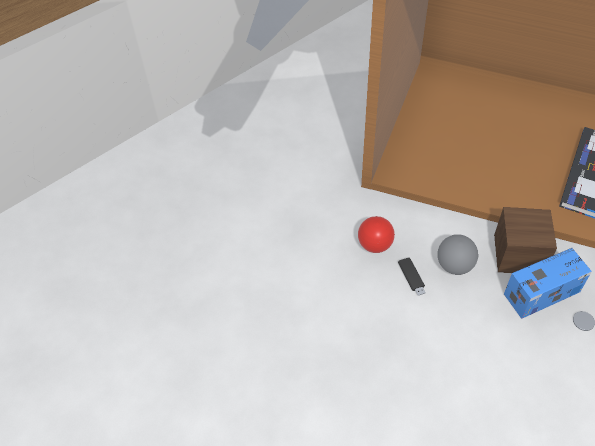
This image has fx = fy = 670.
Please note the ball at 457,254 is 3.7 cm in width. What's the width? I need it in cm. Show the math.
Actual size ≈ 3.7 cm (your figure)
No estimate is needed, so the answer is 3.7 cm.
